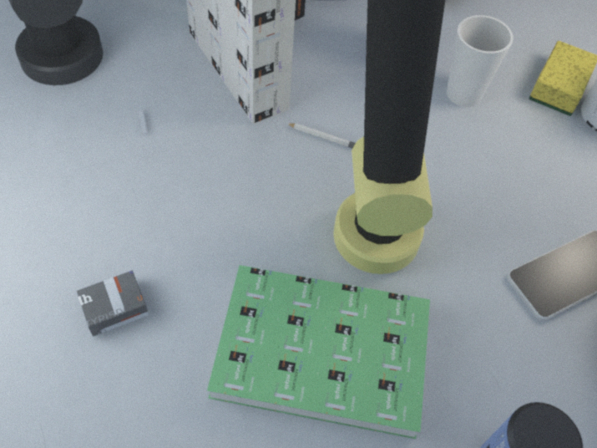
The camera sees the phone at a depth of 82.5 cm.
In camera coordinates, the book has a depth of 74.1 cm.
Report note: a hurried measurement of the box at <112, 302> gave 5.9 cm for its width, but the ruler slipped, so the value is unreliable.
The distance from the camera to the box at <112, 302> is 76.3 cm.
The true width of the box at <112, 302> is 6.4 cm.
